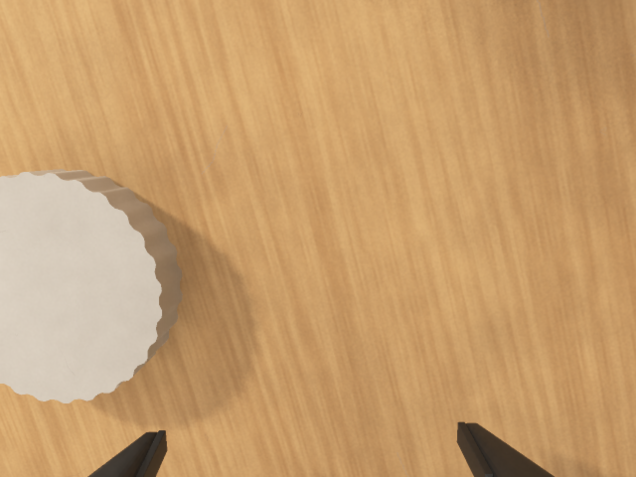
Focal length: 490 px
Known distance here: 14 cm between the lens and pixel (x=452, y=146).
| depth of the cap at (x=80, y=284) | 14 cm |
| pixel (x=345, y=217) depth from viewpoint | 15 cm |
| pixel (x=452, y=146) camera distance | 14 cm |
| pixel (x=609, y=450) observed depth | 15 cm |
